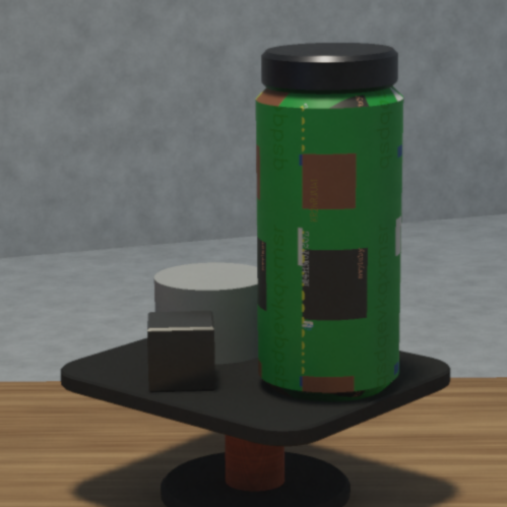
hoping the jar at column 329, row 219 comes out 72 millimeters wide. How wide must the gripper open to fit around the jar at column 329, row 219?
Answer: 60 millimeters
